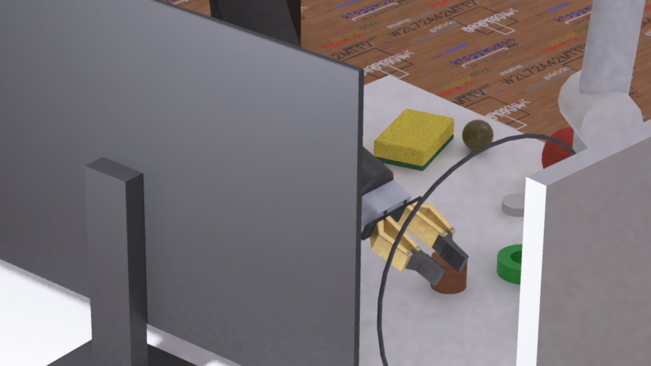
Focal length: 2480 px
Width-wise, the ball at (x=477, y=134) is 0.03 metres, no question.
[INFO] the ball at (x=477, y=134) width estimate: 0.03 metres.
